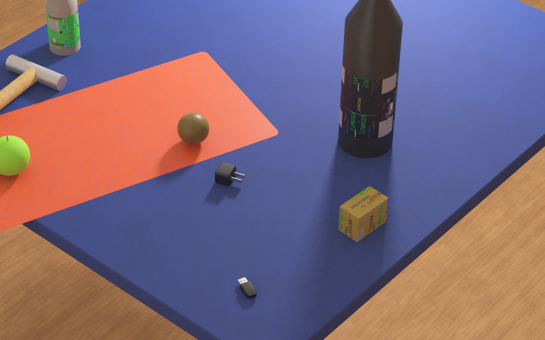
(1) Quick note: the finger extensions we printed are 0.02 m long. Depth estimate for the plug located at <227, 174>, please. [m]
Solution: 2.33 m
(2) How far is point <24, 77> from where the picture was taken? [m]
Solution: 2.51 m
